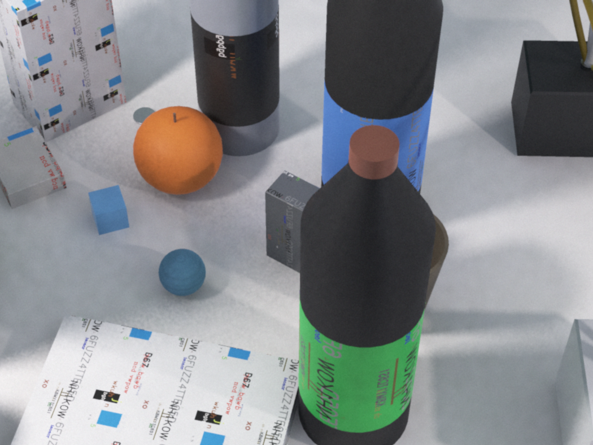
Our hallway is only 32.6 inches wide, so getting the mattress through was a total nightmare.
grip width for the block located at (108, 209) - 1.1 inches
